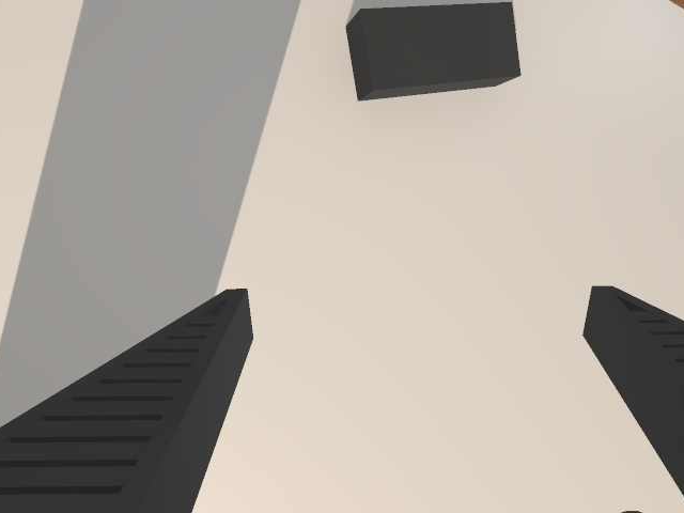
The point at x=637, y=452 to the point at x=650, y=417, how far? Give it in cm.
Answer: 27.7 centimeters.
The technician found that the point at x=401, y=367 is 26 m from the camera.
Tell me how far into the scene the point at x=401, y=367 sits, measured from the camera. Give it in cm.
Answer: Roughly 26.2 centimeters. The 26 m figure must have the wrong number or unit.
